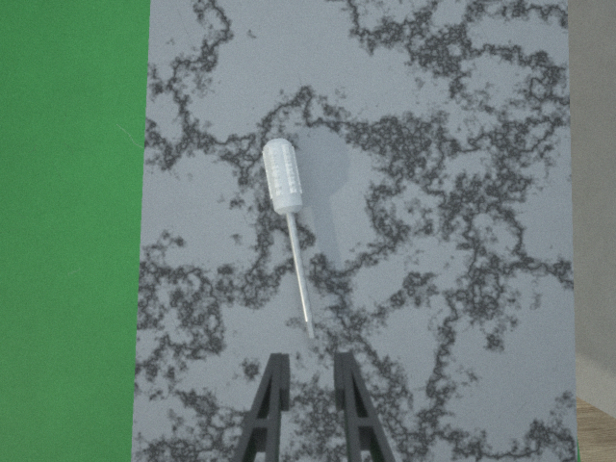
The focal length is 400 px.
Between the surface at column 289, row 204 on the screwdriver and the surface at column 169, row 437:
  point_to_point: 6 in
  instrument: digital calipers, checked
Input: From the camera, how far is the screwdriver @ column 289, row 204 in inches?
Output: ~9 in
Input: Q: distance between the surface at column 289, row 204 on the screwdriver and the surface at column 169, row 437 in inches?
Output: 6 in
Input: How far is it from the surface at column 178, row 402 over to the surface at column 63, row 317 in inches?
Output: ~3 in
